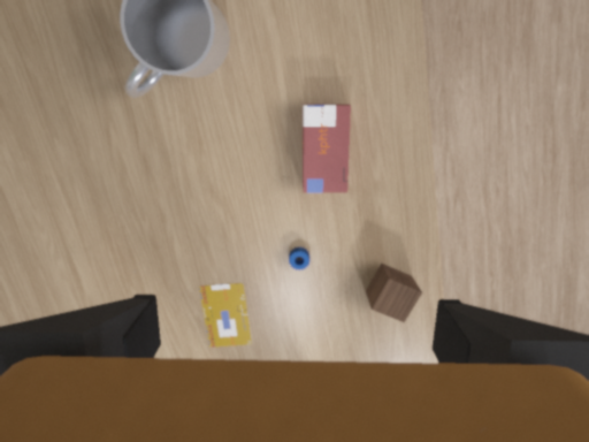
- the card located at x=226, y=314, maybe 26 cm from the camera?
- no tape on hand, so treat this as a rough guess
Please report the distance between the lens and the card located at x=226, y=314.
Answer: Its depth is about 48.7 cm.
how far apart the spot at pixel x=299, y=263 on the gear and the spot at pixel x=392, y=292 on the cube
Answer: Around 10.8 cm.
